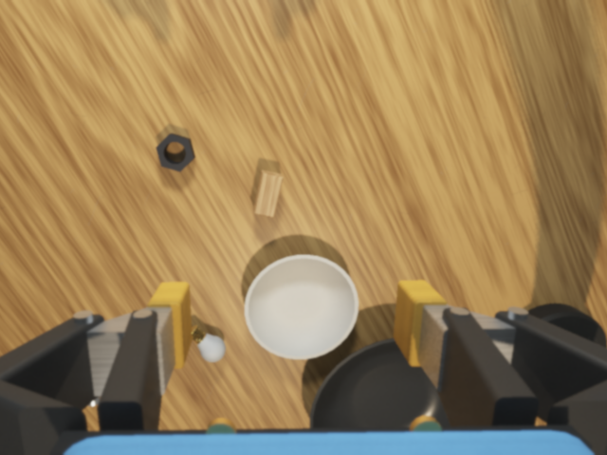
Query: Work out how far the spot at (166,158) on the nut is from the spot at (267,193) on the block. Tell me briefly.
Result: Approximately 0.083 m.
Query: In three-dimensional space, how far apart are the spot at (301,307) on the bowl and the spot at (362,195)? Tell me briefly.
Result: Close to 0.111 m.
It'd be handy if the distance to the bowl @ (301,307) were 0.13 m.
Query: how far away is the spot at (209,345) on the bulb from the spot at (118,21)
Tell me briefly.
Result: My estimate is 0.263 m.
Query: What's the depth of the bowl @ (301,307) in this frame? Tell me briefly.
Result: I'd say 0.368 m.
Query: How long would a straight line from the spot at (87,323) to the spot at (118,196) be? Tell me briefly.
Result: Around 0.25 m.
